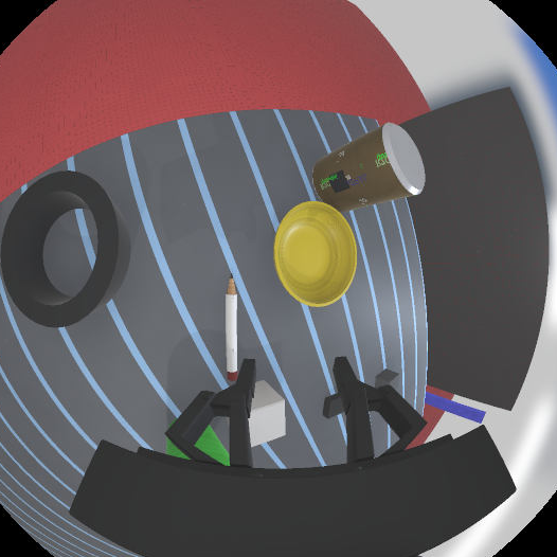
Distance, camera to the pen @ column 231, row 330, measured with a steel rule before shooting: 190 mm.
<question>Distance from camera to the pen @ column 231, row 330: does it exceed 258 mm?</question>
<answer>no</answer>
